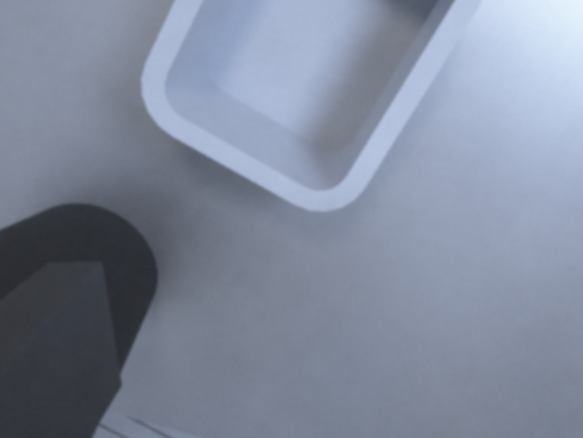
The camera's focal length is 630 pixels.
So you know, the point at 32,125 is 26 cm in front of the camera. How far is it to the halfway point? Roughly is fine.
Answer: 13 cm
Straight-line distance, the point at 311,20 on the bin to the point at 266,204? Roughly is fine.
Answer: 7 cm
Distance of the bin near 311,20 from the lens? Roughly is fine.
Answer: 23 cm
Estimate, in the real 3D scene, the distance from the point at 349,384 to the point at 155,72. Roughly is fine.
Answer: 16 cm
